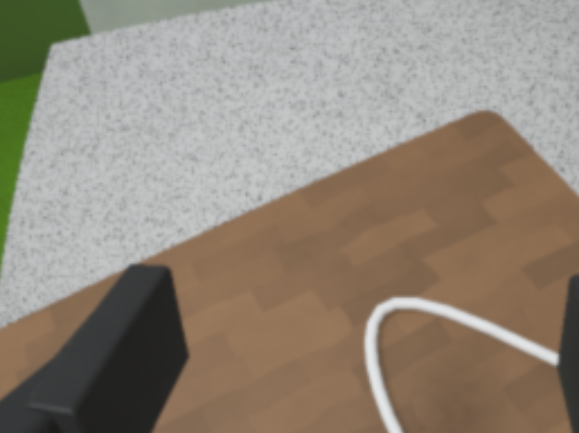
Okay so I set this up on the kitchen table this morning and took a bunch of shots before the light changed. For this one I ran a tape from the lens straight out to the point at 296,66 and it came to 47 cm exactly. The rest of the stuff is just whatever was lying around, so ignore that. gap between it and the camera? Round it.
47 cm.
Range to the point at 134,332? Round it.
Around 10 cm.
